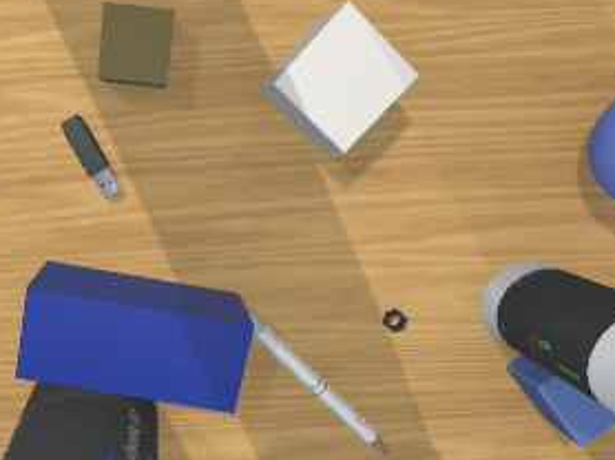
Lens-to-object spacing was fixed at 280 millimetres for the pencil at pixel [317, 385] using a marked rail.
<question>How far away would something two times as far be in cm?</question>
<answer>It works out to 56 centimetres.</answer>
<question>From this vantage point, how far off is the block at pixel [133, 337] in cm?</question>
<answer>The camera is 21.7 centimetres from the block at pixel [133, 337].</answer>
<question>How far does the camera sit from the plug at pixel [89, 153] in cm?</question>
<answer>The depth is 23.6 centimetres.</answer>
